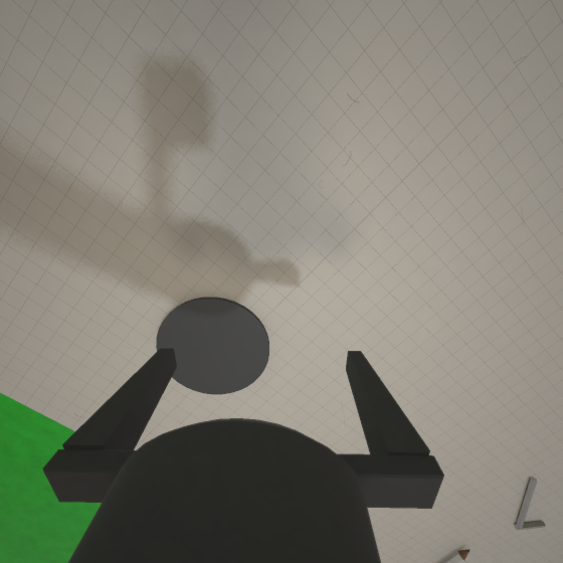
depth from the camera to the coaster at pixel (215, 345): around 20.3 centimetres
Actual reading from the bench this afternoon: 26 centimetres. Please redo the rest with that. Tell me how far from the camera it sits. 26 centimetres
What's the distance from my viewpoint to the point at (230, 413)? around 29.8 centimetres
